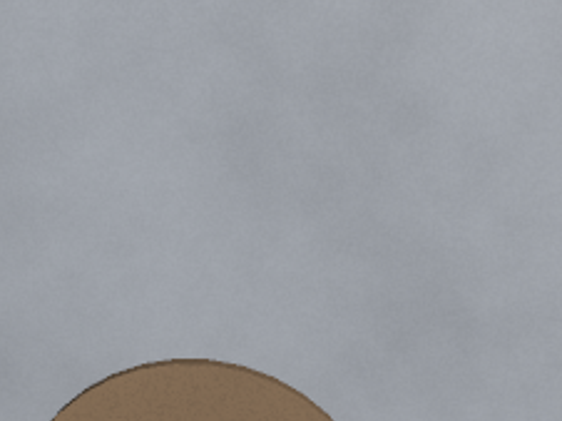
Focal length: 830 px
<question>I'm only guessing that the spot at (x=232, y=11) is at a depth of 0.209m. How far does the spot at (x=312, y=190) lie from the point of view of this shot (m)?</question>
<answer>0.185m</answer>
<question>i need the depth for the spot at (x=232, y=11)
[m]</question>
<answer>0.179m</answer>
